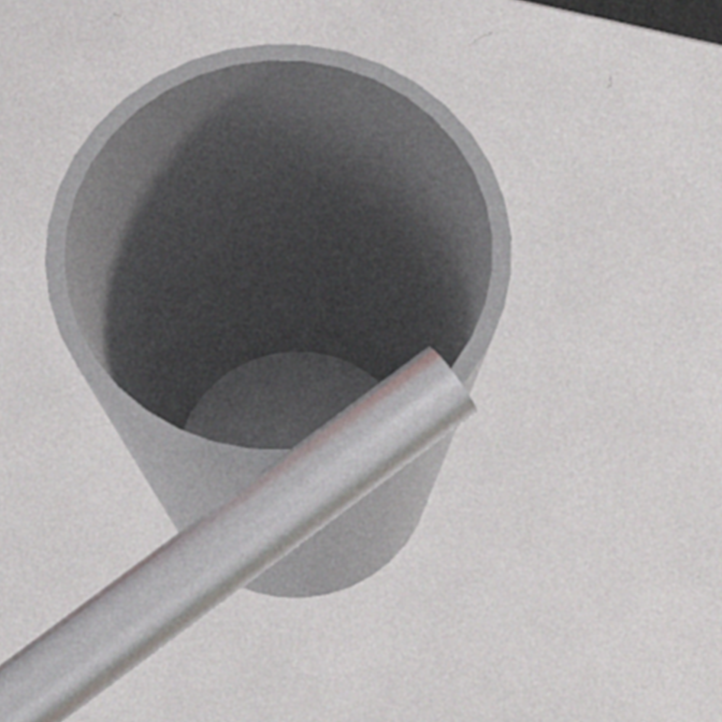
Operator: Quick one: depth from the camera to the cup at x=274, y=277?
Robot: Around 499 mm.
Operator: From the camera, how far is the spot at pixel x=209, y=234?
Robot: Around 479 mm.
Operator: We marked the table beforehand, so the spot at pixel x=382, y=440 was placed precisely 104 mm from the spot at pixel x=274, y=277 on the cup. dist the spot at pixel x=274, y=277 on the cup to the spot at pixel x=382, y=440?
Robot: 104 mm.
